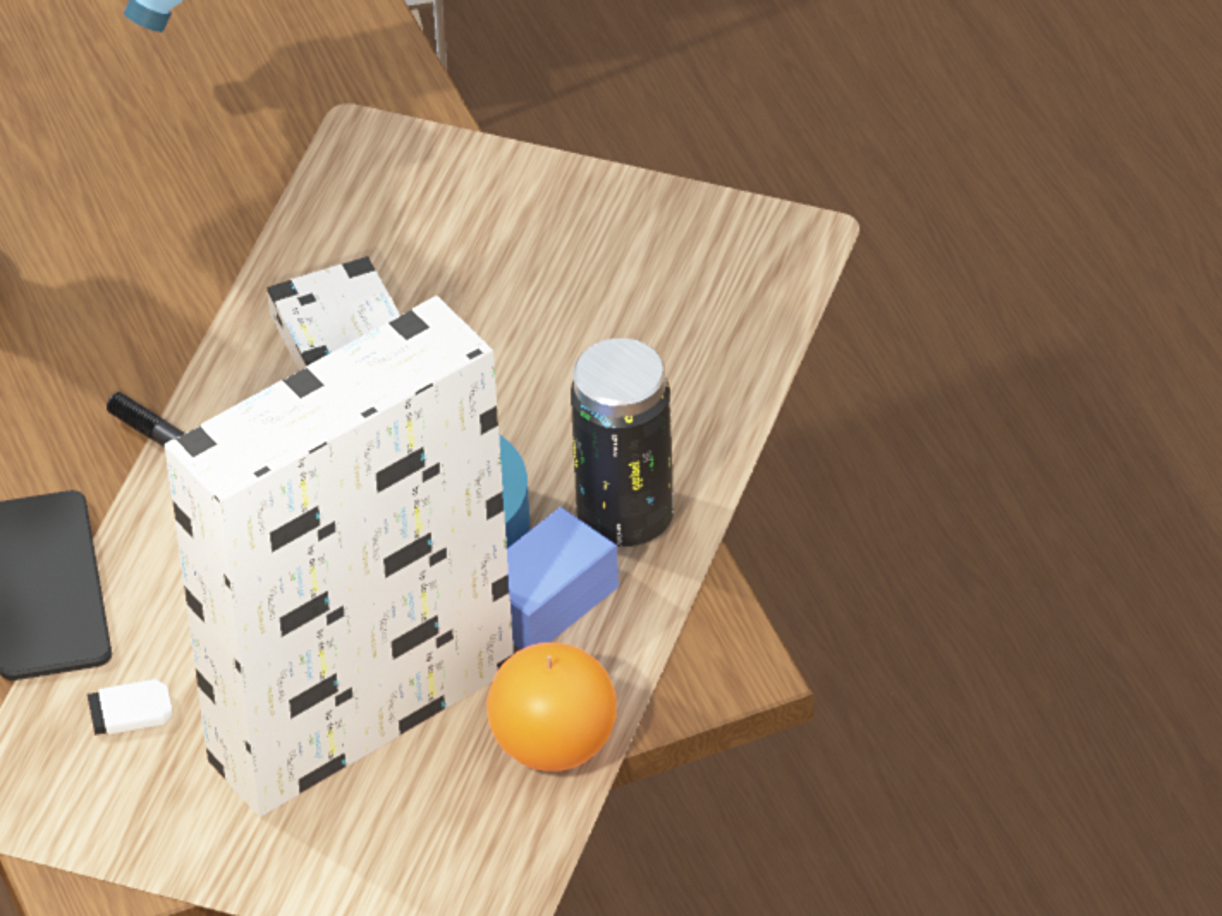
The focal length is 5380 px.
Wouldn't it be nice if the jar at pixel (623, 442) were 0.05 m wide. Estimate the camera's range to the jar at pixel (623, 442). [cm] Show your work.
Physical size: about 6.1 cm
Endpoints: (572, 444), (670, 440)
Size in the image = sqrt((670 - 572)^2 + (444 - 440)^2) = 98 px
Distance = focal length * physical size / size in the image = 5380 * 6.1 / 98 = 334.9 cm
